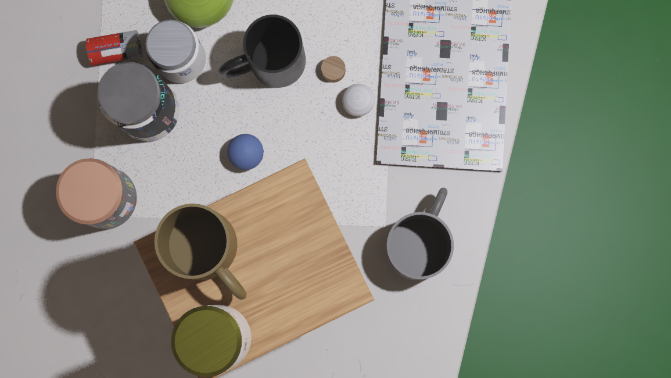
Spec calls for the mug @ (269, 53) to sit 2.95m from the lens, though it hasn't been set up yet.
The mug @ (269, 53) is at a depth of 1.63m.
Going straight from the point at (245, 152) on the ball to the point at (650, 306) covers 1.06m.
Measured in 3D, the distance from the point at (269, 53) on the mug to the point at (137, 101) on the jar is 0.21m.
